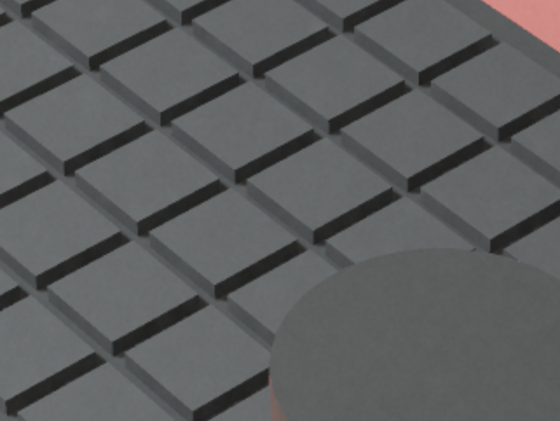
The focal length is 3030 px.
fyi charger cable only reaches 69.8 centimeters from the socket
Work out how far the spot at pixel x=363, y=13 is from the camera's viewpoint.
50.3 centimeters.
